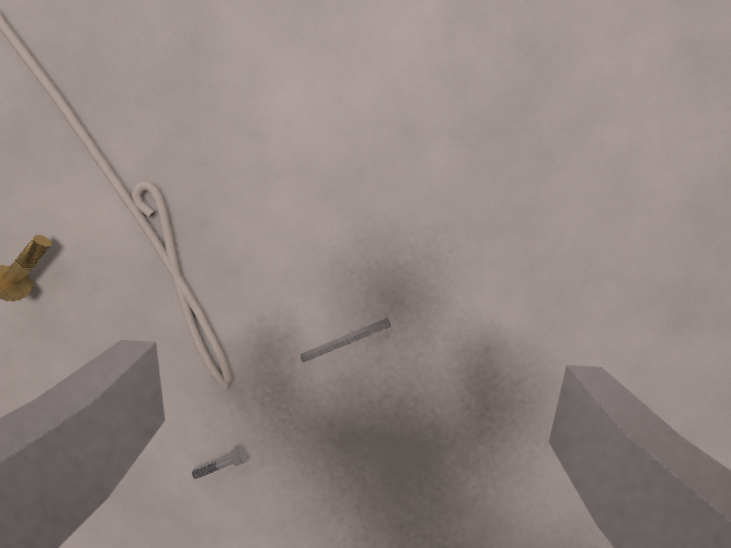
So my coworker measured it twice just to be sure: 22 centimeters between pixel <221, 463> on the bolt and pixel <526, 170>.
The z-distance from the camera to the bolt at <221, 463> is 23 centimeters.
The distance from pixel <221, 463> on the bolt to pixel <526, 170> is 22 centimeters.
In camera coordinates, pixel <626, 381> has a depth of 22.4 centimeters.
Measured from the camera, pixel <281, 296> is 21.1 centimeters away.
